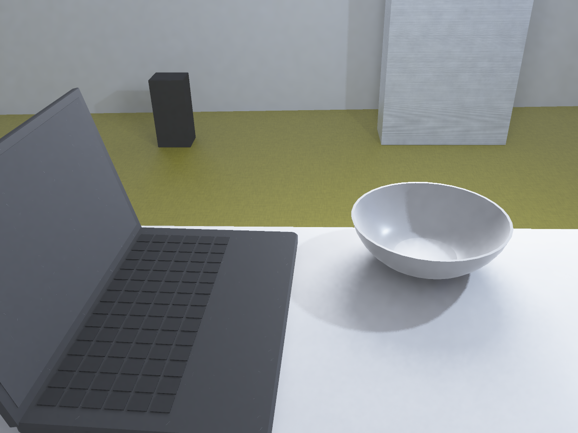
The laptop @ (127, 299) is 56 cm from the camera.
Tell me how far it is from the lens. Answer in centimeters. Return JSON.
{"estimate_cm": 56}
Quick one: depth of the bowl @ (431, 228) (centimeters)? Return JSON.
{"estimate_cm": 67.7}
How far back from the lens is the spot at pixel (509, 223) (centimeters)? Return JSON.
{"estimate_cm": 59.7}
